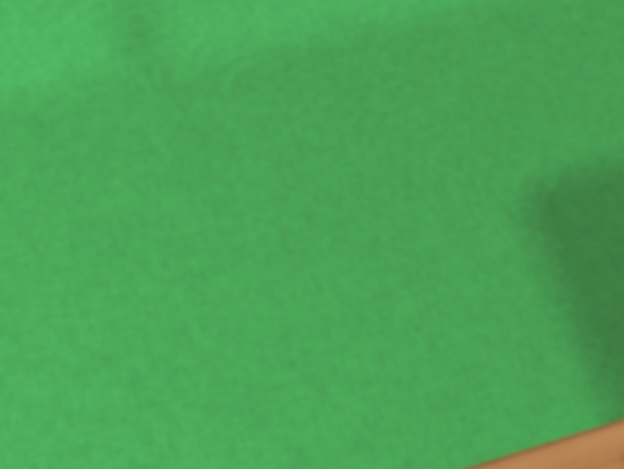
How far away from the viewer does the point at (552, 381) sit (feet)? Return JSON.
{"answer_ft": 4.5}

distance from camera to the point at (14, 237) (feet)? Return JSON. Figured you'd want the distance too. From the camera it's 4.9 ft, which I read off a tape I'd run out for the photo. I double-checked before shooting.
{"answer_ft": 4.9}

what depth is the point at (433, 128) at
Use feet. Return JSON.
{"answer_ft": 5.2}

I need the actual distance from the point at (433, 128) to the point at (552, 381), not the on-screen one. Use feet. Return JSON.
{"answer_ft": 1.5}

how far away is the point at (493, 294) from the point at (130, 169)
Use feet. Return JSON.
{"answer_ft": 1.9}

